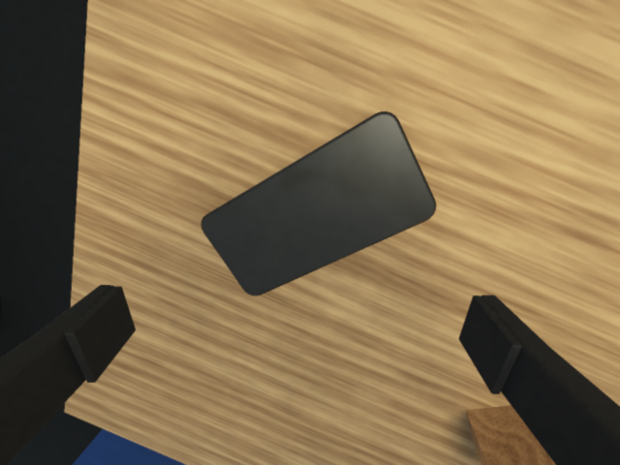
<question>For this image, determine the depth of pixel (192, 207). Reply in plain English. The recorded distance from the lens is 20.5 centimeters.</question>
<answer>That's 20.5 centimeters.</answer>
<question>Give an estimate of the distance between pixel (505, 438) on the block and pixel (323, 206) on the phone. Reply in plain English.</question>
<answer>Straight line: 21.4 centimeters.</answer>
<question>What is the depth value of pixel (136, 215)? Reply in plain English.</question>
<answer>The depth is 21.4 centimeters.</answer>
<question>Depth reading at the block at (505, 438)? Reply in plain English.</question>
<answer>The camera is 20.4 centimeters from the block at (505, 438).</answer>
